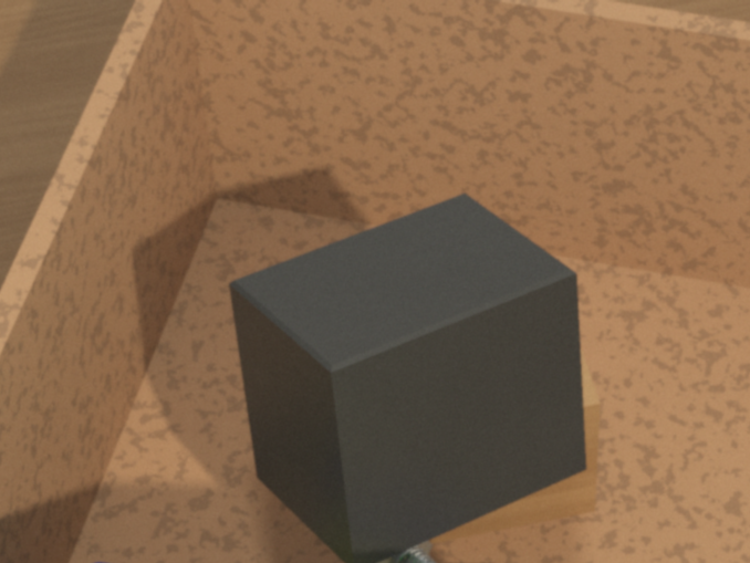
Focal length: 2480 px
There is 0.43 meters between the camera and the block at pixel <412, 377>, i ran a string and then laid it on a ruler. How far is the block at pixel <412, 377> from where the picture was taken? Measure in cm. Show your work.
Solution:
Depth = 43.0 cm, as given
There's nothing to calculate: the depth is 43.0 cm.
